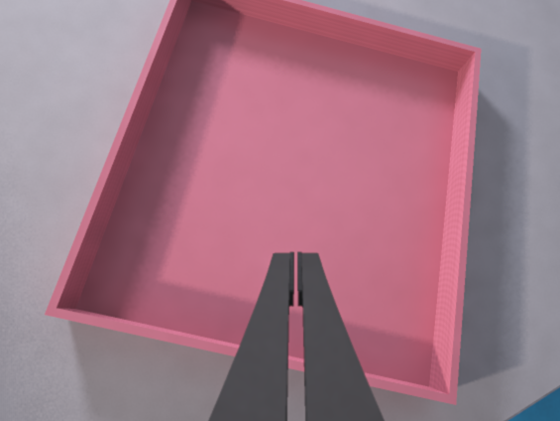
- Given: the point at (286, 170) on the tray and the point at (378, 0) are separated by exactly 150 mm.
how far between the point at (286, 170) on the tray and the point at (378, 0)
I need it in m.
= 0.15
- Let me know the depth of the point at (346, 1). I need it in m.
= 0.262
